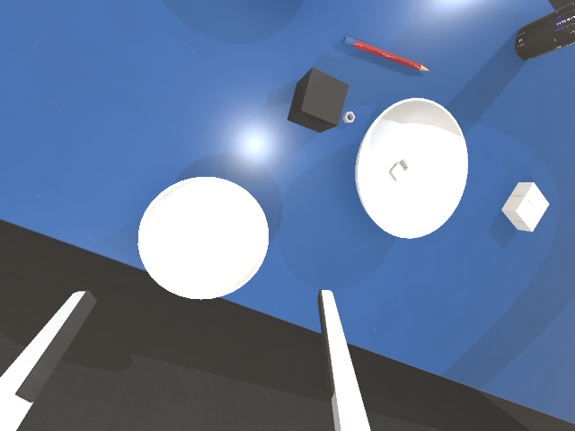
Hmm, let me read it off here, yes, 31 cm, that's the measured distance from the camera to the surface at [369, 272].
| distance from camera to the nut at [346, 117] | 27 cm. |
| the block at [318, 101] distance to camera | 22 cm. |
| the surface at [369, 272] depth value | 31 cm. |
